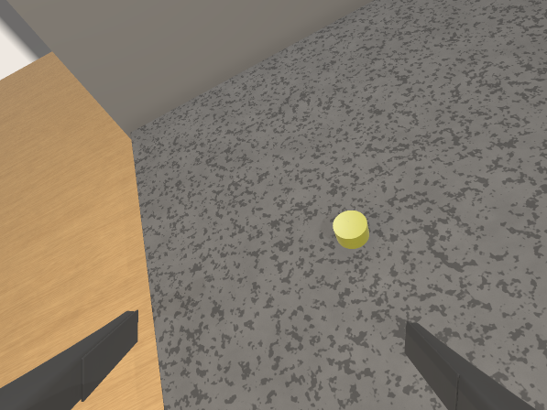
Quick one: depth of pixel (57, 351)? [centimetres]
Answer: 132.6
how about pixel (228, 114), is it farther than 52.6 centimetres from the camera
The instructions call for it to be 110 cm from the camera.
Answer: Yes
